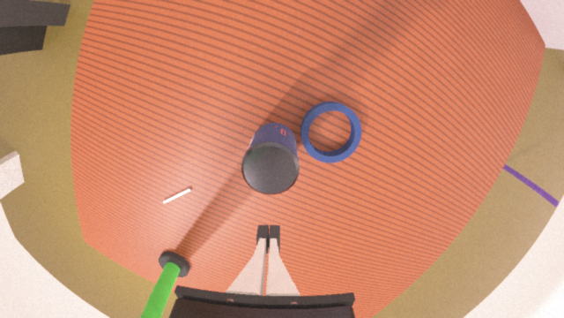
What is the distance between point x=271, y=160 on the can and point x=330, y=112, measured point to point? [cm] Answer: My estimate is 14.9 centimeters.
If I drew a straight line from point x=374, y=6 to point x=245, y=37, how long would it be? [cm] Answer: That's roughly 21.9 centimeters.
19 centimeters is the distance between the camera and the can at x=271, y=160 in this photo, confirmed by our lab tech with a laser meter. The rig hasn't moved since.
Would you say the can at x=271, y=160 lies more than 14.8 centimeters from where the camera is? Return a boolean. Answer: true
